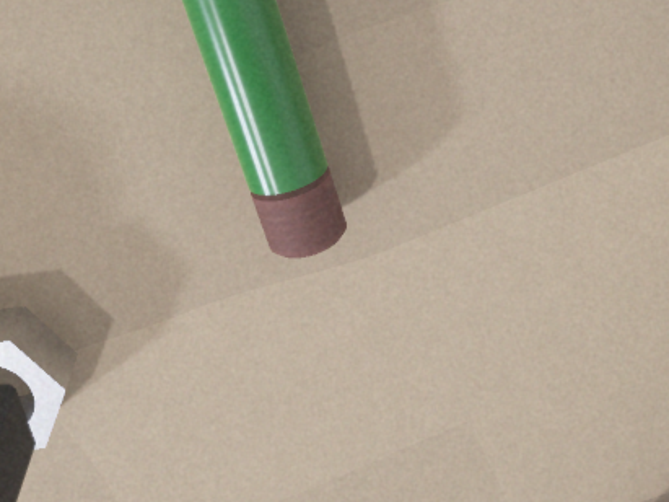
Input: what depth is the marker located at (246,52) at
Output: about 6.2in
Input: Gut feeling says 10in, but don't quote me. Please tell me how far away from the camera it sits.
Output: about 6.2in
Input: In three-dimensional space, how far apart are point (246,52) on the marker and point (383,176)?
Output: about 1.2in
